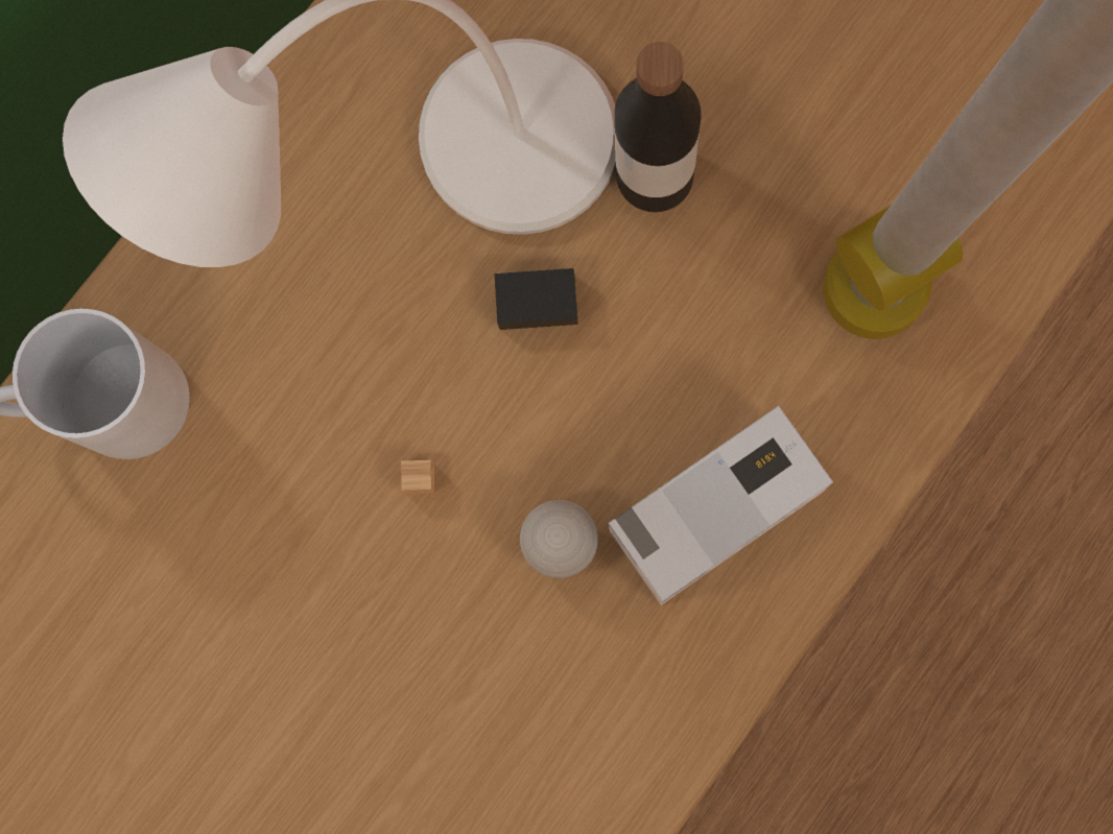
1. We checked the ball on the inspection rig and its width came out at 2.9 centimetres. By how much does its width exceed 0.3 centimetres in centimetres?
2.6 centimetres.
